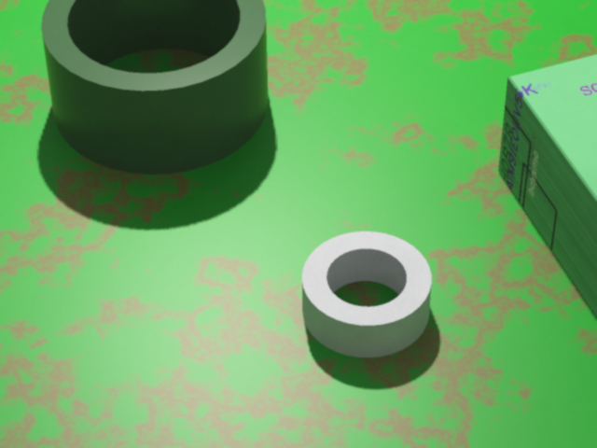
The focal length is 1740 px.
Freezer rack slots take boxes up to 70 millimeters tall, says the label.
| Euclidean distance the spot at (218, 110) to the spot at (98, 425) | 158 millimeters |
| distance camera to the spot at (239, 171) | 763 millimeters |
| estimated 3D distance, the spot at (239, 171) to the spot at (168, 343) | 103 millimeters |
